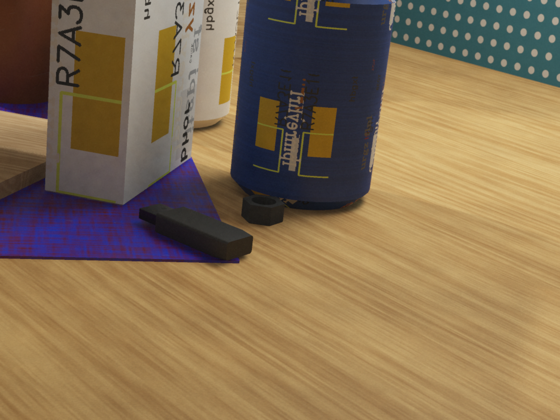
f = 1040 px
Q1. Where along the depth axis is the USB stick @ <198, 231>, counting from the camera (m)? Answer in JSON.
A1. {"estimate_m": 0.405}

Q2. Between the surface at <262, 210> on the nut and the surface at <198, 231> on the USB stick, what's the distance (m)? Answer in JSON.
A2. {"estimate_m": 0.048}

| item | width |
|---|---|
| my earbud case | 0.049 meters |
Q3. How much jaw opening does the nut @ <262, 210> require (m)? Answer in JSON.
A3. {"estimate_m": 0.018}

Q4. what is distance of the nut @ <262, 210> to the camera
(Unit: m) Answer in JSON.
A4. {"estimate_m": 0.445}

